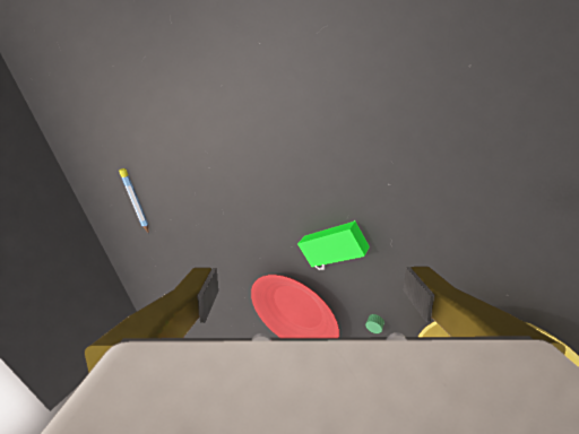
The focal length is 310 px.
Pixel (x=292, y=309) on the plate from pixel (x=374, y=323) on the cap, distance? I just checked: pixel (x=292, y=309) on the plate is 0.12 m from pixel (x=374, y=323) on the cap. 0.12 m
